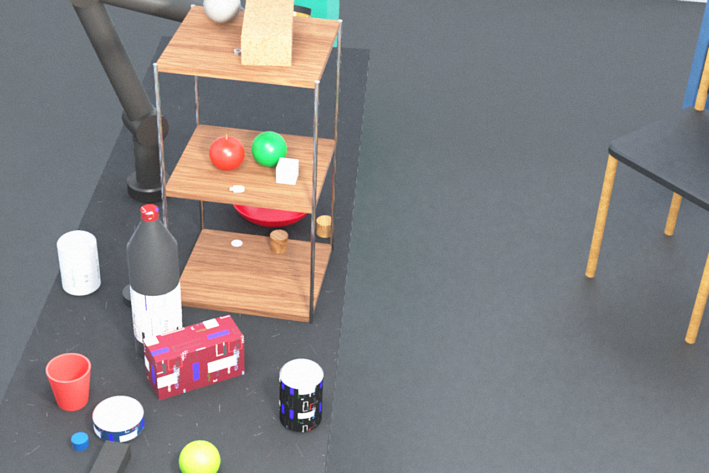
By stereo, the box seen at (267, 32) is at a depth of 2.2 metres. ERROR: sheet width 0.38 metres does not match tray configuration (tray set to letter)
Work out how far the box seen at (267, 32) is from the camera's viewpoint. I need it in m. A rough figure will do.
2.2 metres
